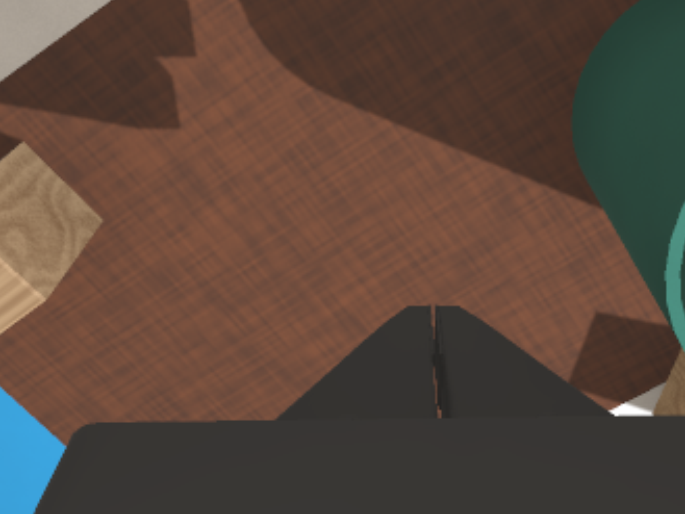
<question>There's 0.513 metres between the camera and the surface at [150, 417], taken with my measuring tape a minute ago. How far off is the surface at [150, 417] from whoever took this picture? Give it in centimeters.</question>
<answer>51.3 centimetres</answer>
